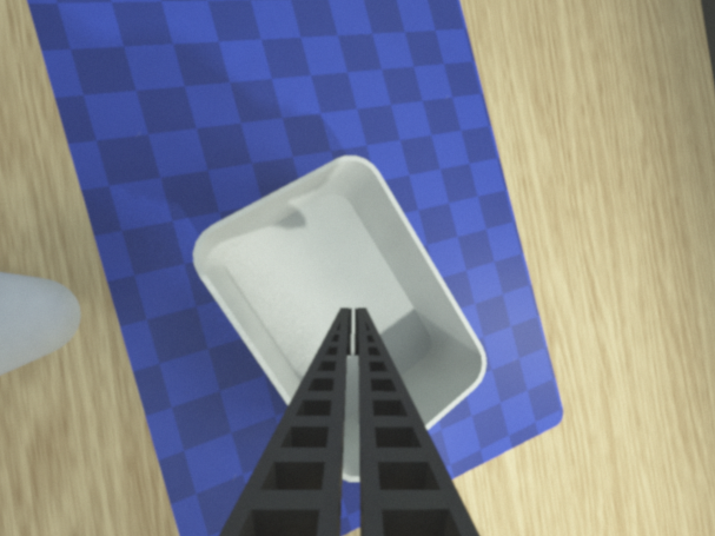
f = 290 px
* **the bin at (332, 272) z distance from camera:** 9 inches.
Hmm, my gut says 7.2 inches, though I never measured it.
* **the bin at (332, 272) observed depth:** 9 inches.
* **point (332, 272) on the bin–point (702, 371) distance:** 17.4 inches.
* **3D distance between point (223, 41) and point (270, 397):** 10.5 inches.
